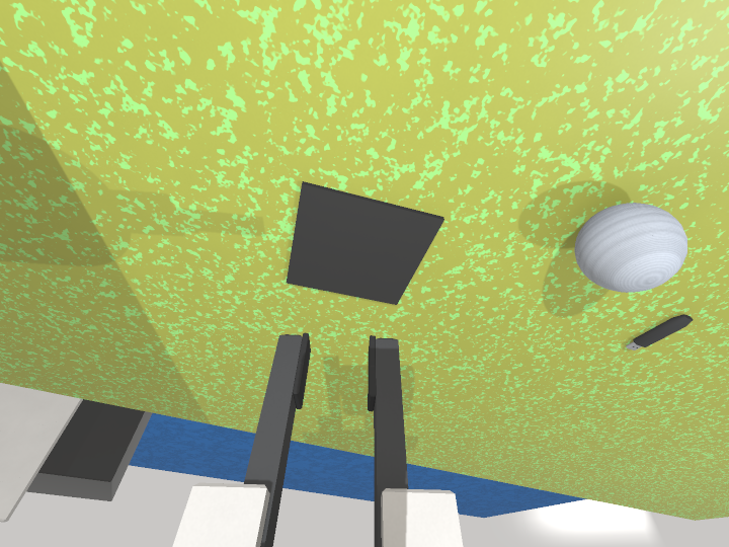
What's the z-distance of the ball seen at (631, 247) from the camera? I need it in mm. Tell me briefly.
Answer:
The ball seen at (631, 247) has a depth from the camera of 136 mm.
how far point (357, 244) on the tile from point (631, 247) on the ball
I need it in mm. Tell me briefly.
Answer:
The distance from point (357, 244) on the tile to point (631, 247) on the ball is 119 mm.
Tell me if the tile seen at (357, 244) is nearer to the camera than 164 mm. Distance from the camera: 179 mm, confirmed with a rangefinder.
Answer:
nope
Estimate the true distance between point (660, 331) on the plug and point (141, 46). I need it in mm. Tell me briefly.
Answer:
Taking depth into account, point (660, 331) on the plug and point (141, 46) are 316 mm apart.
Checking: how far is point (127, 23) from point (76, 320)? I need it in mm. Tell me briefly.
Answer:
The Euclidean distance from point (127, 23) to point (76, 320) measures 217 mm.
